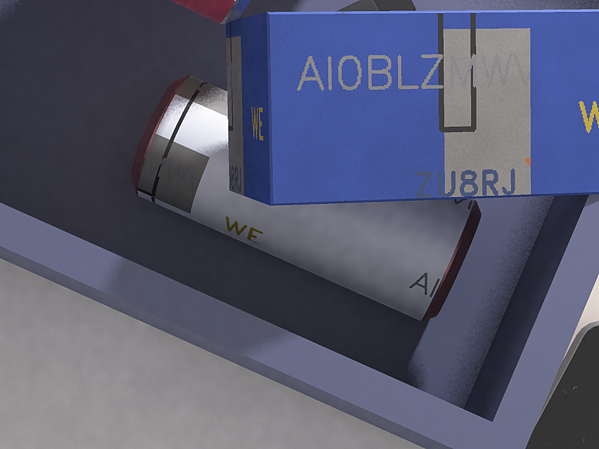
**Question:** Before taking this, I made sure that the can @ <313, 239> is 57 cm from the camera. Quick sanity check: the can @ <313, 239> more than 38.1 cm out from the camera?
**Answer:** Yep.

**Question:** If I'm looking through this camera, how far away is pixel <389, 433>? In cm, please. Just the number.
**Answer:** 60.9

